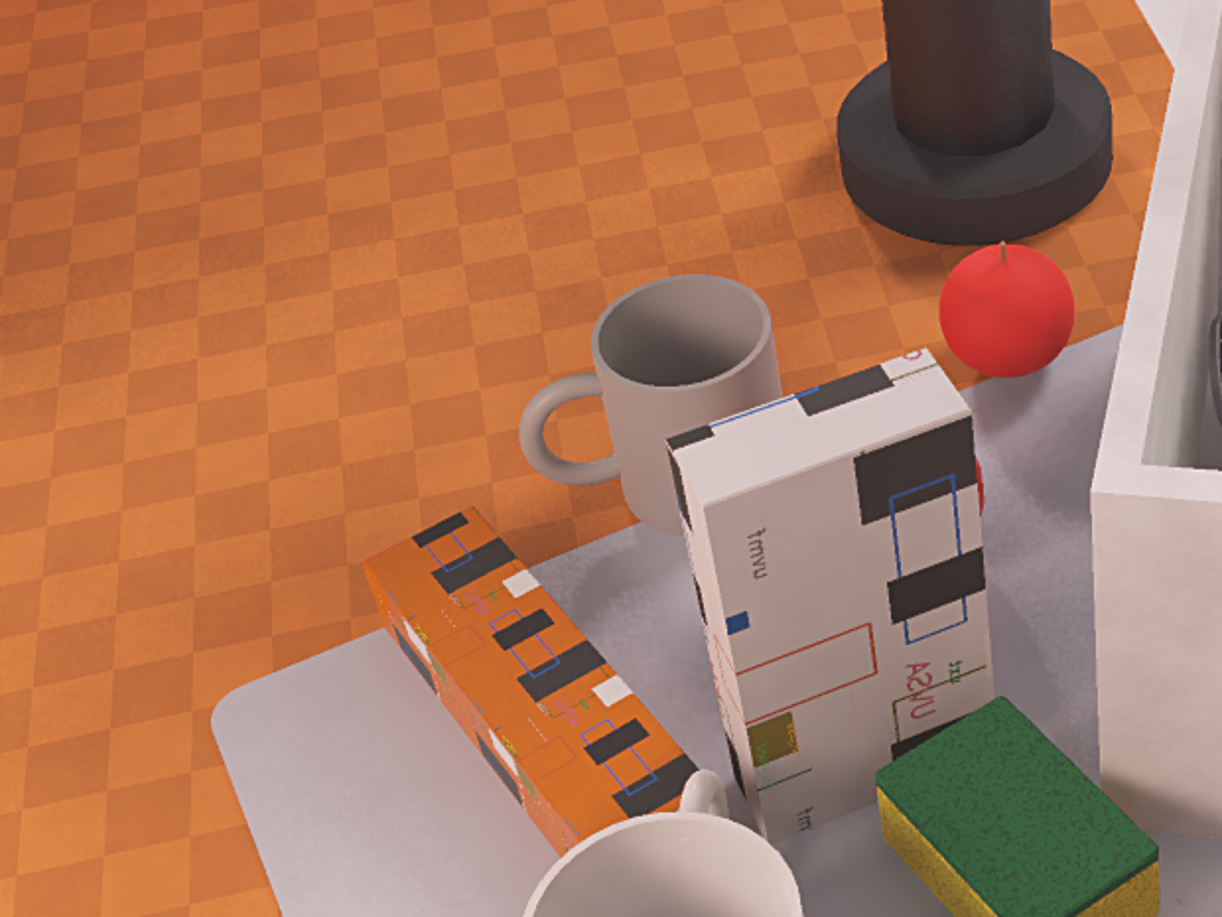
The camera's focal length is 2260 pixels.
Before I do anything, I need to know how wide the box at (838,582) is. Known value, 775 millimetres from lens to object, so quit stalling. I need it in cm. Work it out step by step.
Distance ≈ 77.5 cm, as given
Opposite edges: (703, 626), (981, 569)
Span in the image = √((981 - 703)² + (626 - 569)²) = 284 px
Physical span = distance × span in the image / focal length = 77.5 × 284 / 2260 = 9.7 cm
